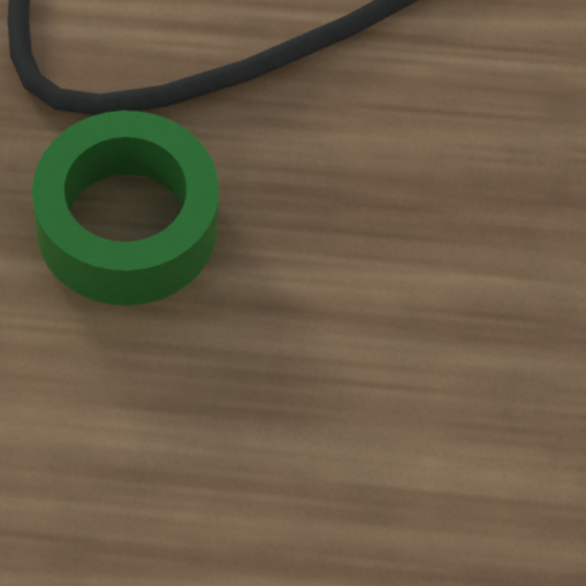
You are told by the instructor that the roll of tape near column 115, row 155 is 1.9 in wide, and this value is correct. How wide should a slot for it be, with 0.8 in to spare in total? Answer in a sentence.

Going by the figure you gave, it's 2.7 in.

